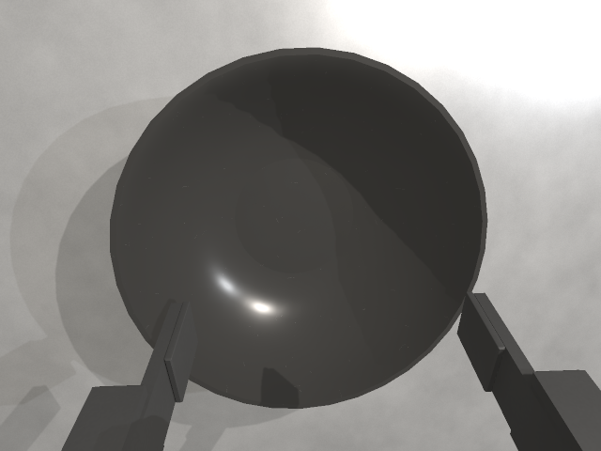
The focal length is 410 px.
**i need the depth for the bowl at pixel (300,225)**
about 0.279 m

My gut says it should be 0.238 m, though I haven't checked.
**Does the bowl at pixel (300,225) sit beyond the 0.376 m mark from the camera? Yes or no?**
no

